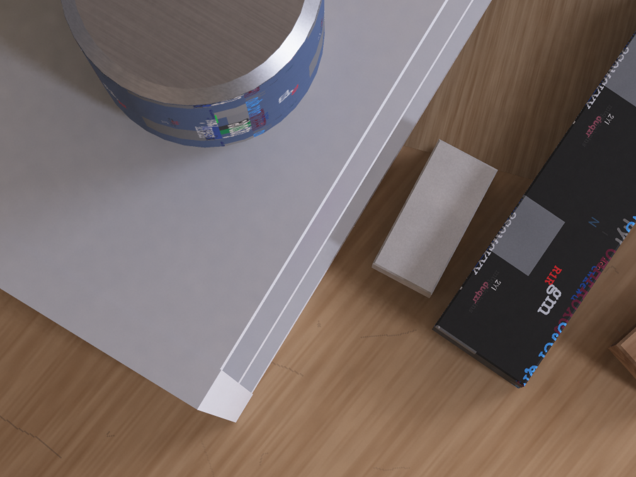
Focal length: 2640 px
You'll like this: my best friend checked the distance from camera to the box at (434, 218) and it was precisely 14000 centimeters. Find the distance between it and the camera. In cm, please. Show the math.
14000 centimeters can't be right, so I'll go by the picture.
True size ≈ 2.9 cm
Edges: (405, 203), (463, 234)
Size in pixels = sqrt((463 - 405)^2 + (234 - 203)^2) = 66 px
Distance from the camera = focal length * true size / size in pixels = 2640 * 2.9 / 66 = 116.0 cm
